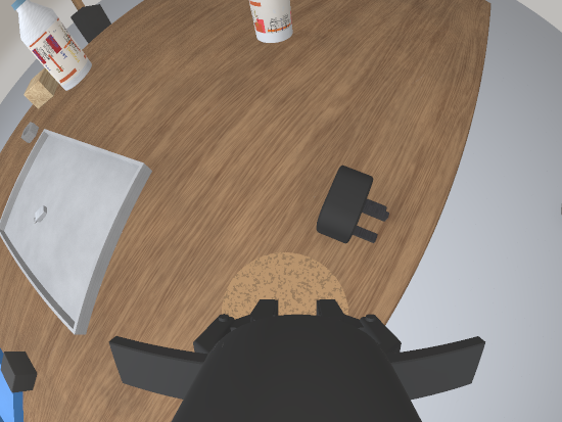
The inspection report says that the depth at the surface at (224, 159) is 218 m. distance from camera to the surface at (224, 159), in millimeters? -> It looks closer to 218 mm, so I'd double-check that 218 m.
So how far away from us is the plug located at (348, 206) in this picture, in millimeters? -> 151 mm
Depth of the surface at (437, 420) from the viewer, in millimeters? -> 580 mm
